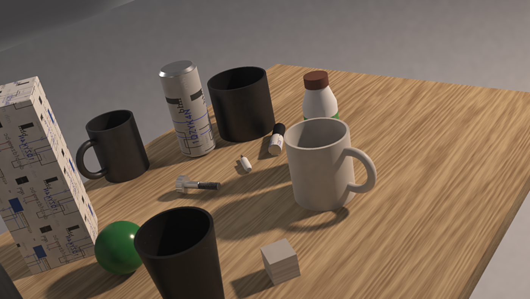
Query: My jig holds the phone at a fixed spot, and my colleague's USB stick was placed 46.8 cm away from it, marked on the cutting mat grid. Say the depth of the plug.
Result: approximately 69.1 cm
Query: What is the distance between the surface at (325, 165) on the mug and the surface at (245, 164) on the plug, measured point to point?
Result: approximately 16.2 cm
